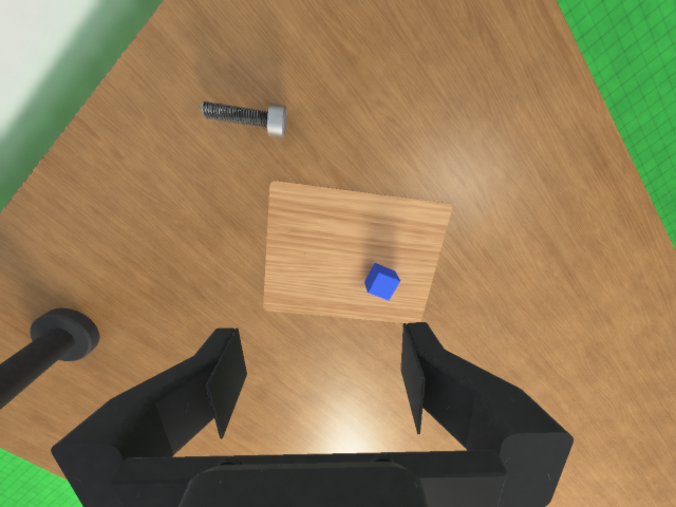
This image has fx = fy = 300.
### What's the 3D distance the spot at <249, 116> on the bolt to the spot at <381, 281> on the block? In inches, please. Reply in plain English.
From the spot at <249, 116> on the bolt to the spot at <381, 281> on the block it is 11.1 inches.

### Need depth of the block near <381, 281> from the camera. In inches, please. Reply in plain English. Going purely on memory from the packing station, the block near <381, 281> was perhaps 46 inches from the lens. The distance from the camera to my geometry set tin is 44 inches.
The distance from the camera to the block near <381, 281> is 17.2 inches.

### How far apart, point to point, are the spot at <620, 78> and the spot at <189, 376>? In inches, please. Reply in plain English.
A string stretched from the spot at <620, 78> to the spot at <189, 376> would measure 56.8 inches.

